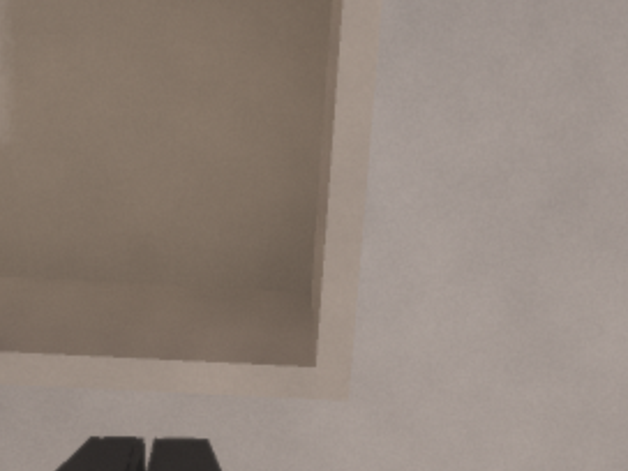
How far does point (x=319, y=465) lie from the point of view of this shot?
230 millimeters

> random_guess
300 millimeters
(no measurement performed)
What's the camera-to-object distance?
230 millimeters

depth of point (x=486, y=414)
227 millimeters

